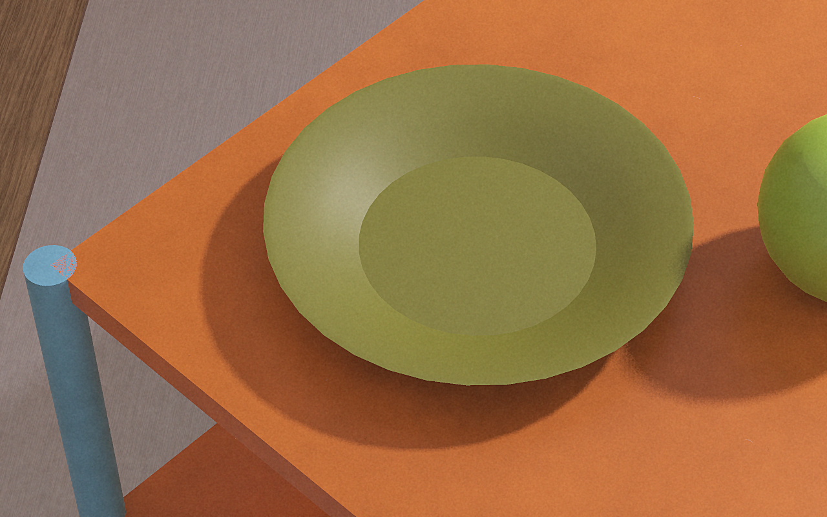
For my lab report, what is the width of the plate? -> 15.6 cm wide.
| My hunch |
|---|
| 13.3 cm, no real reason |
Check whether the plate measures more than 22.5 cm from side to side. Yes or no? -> No.
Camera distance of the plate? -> It's roughly 77.2 cm from the lens.
